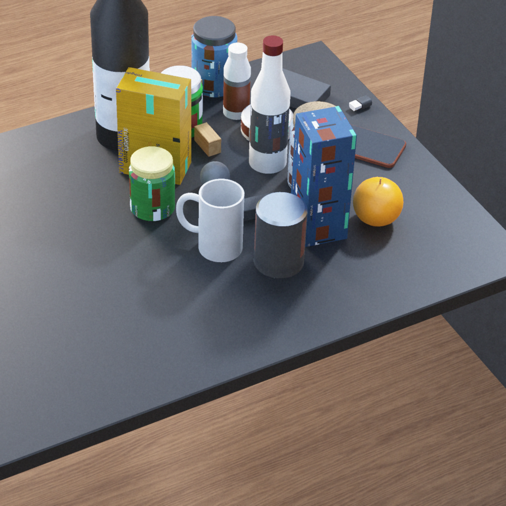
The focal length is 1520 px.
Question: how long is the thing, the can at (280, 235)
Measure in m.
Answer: Approximately 0.13 meters

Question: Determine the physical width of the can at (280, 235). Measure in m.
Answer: Approximately 0.07 meters

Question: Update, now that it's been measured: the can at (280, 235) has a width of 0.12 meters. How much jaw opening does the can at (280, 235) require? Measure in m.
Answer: 0.12 meters

